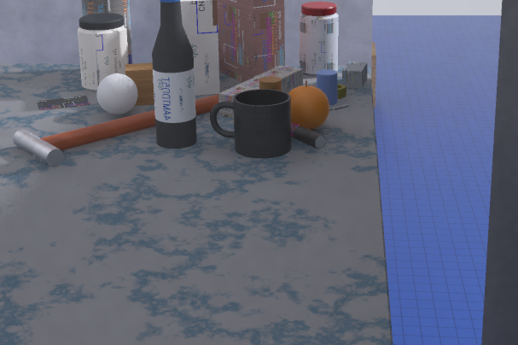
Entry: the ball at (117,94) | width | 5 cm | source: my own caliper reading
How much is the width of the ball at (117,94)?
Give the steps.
Real span = 5.0 cm (as stated)
No estimate is needed, so the answer is 5.0 cm.
